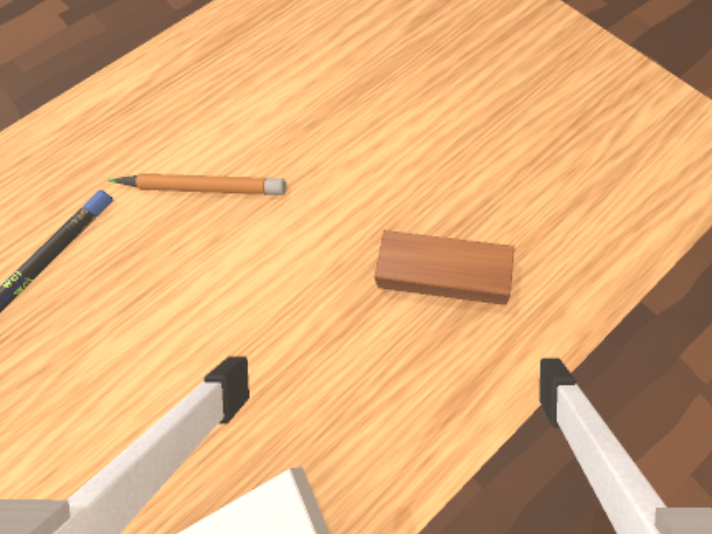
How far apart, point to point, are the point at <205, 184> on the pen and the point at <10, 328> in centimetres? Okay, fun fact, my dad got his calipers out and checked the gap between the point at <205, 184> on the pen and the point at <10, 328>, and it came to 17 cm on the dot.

17

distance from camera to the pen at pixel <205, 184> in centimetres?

38.8

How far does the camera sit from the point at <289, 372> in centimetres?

33.5

